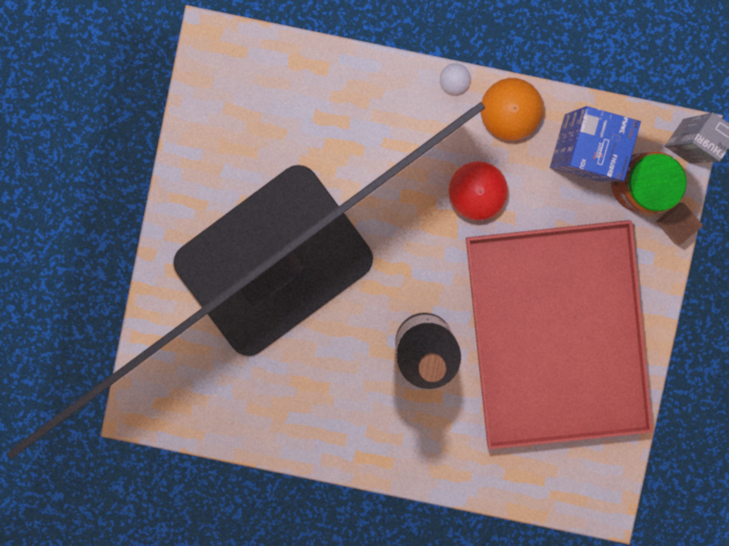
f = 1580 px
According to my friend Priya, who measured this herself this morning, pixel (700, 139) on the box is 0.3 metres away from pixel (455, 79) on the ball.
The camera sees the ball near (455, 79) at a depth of 1.8 metres.
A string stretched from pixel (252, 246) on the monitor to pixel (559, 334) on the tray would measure 0.4 metres.
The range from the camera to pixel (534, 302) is 1.9 metres.
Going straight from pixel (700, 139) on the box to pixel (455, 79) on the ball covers 0.3 metres.
